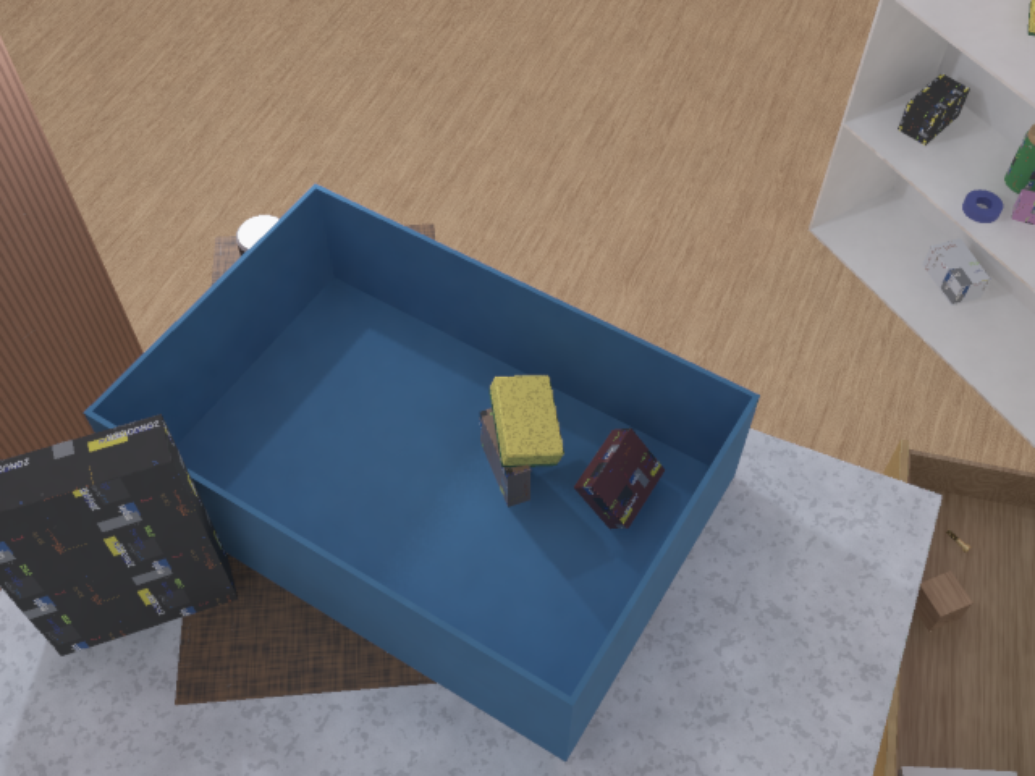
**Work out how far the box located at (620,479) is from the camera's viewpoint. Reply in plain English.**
Relative to the camera, the box located at (620,479) sits at a depth of 1.28 m.

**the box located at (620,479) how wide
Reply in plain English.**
The span of the box located at (620,479) from edge to edge is 0.08 m.

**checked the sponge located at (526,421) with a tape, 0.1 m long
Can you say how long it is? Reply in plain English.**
The span of the sponge located at (526,421) along its longest direction is 0.1 m.

